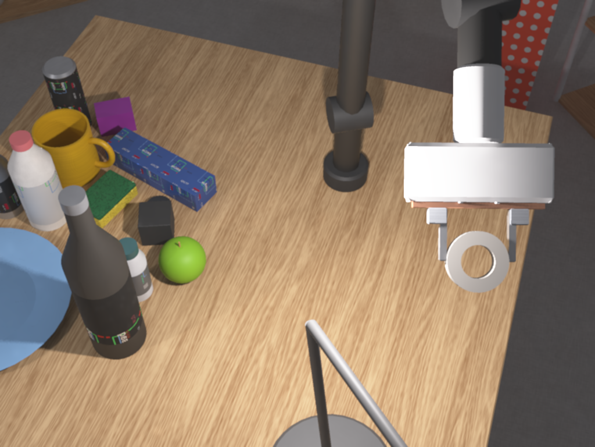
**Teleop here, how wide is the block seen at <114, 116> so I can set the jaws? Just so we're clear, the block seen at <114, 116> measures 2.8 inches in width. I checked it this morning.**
2.8 inches

